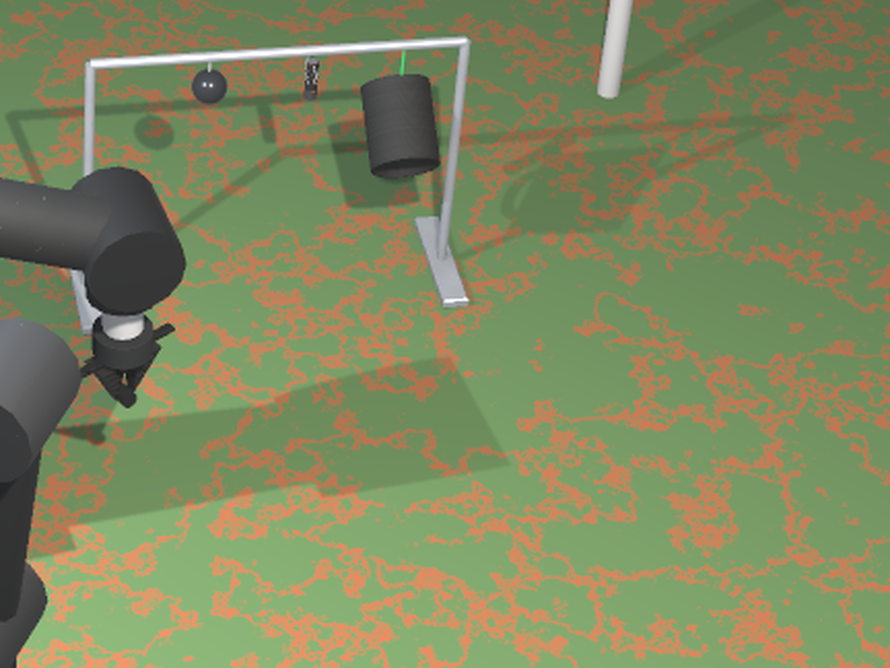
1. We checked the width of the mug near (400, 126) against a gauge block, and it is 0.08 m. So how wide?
0.08 m
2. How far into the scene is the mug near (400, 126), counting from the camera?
roughly 3.79 m
